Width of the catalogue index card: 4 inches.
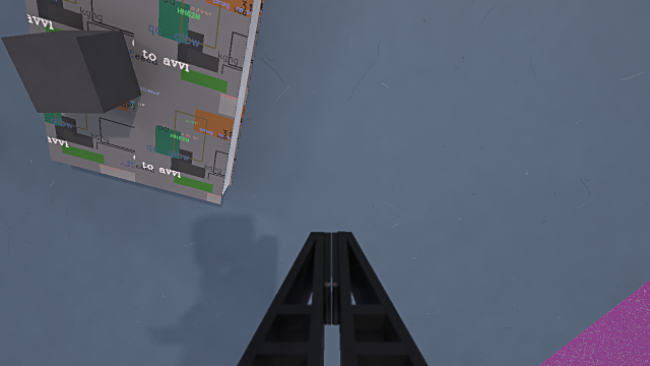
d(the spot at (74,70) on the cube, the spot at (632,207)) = 15 inches
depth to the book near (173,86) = 7.2 inches
